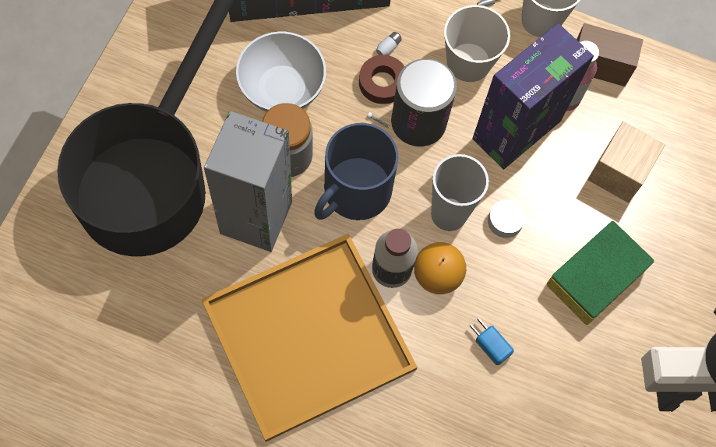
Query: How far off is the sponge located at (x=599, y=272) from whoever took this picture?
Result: 1271 mm
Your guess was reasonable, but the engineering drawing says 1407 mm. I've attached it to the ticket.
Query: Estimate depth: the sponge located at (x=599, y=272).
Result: 1407 mm
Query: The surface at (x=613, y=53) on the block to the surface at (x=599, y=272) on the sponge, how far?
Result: 333 mm
